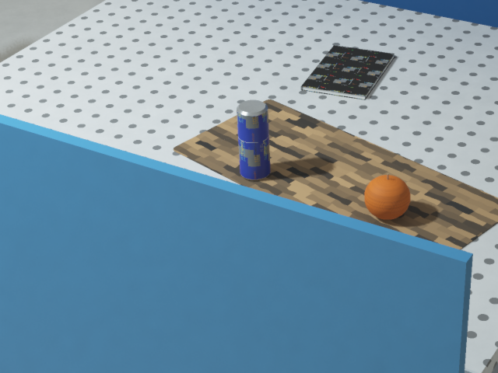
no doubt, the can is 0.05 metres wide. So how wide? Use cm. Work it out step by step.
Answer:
Physical size ~ 5.0 cm (from the question)
No estimate is needed, so the answer is 5.0 cm.
